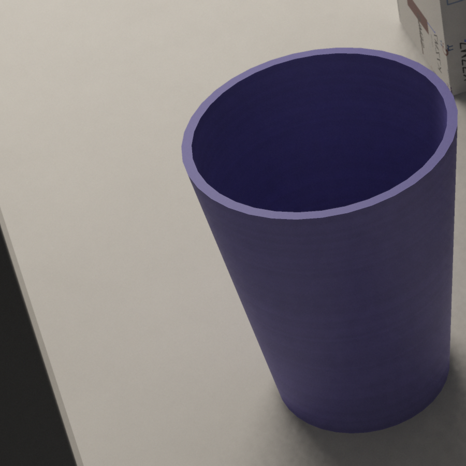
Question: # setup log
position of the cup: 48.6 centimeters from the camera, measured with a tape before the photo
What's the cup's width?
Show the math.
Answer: Distance from the camera = 48.6 cm (as stated)
Edge pixels: (213, 235), (453, 243)
Span in the image = sqrt((453 - 213)^2 + (243 - 235)^2) = 240 px
Focal length ≈ 1780 px
Actual span = distance from the camera * span in the image / focal length = 48.6 * 240 / 1780 = 6.6 cm
